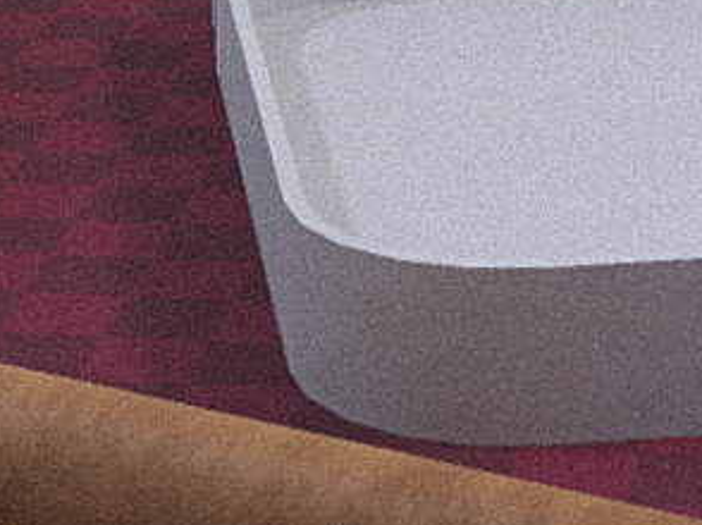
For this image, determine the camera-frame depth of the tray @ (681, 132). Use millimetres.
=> 638
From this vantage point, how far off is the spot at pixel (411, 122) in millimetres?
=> 647
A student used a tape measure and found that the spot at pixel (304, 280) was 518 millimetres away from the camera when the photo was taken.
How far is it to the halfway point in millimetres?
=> 259
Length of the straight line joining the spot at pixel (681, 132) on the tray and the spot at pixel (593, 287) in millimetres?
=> 147
